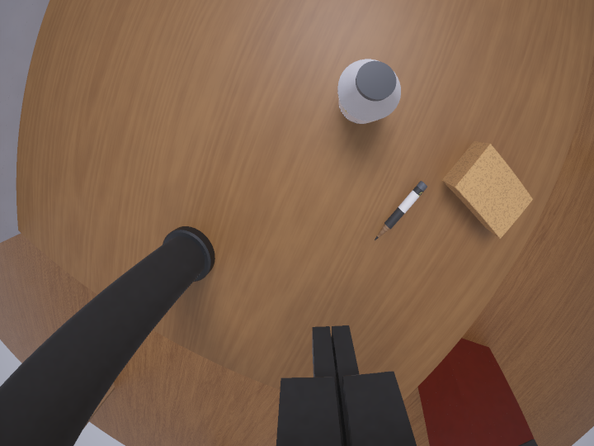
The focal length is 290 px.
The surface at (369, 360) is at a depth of 460 mm.
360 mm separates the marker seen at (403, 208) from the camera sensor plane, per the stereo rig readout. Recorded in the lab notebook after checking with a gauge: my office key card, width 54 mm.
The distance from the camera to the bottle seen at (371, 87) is 190 mm.
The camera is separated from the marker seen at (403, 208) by 360 mm.
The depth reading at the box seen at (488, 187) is 297 mm.
